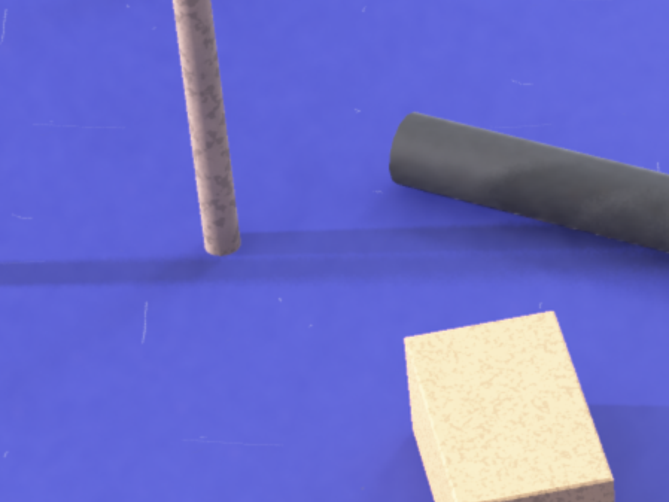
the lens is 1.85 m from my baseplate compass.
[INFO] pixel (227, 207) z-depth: 1.44 m.
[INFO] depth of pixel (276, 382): 1.4 m.
